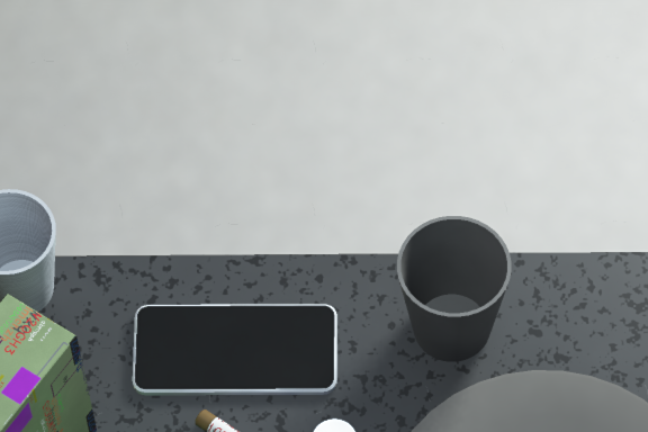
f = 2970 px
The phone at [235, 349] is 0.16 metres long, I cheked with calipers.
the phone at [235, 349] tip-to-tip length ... 0.16 metres
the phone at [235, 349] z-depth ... 2.35 metres
